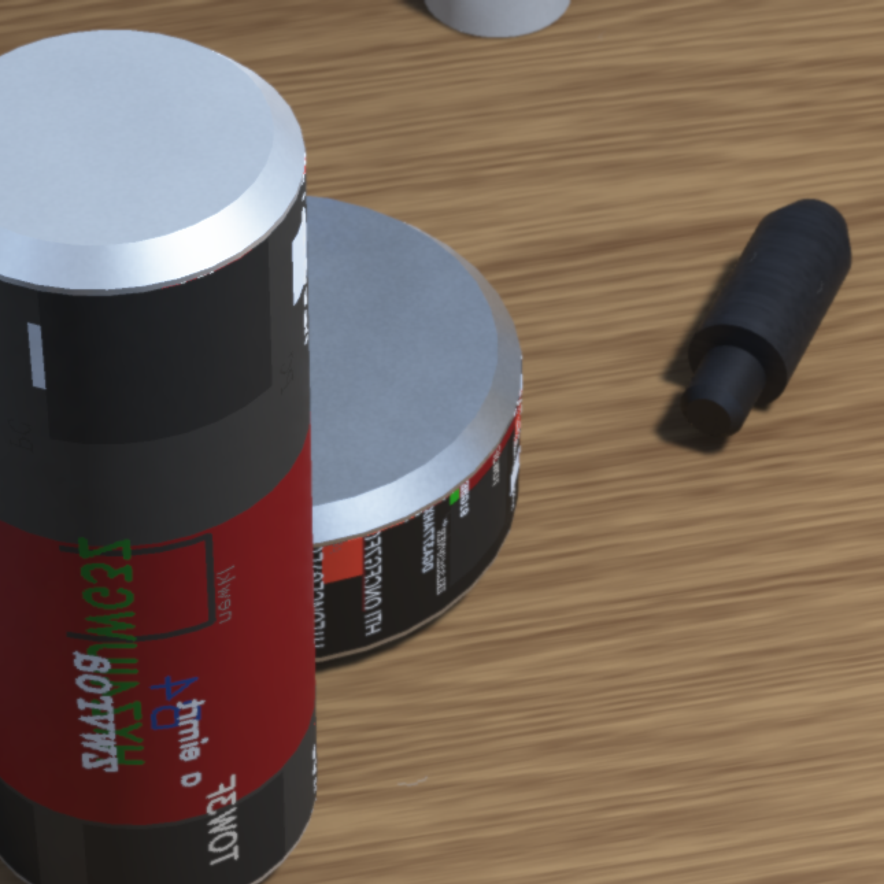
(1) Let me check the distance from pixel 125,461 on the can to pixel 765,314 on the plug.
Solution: That's roughly 17.7 centimetres.
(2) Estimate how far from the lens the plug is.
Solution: Around 64.8 centimetres.
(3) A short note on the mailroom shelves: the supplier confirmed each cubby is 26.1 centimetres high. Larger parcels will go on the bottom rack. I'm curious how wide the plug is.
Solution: 1.8 centimetres, roughly.
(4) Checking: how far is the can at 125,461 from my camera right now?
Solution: Looks like 50.8 centimetres.
